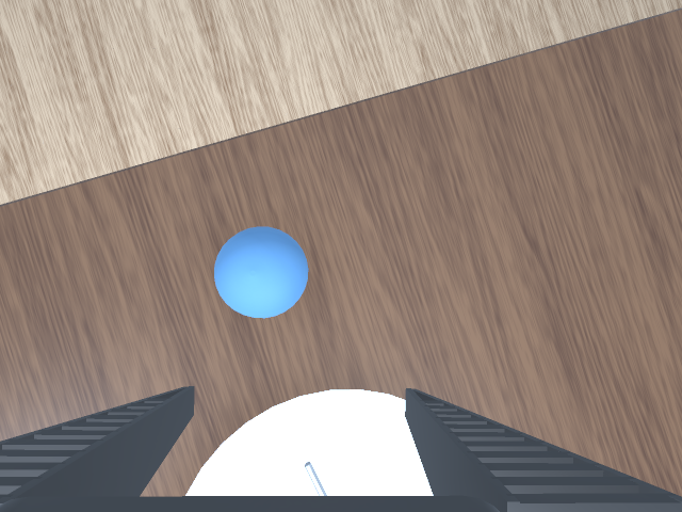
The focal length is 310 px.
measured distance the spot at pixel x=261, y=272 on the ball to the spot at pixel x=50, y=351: 5.1 inches
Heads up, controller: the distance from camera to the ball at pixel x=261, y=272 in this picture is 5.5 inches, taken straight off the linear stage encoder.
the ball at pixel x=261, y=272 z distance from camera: 5.5 inches
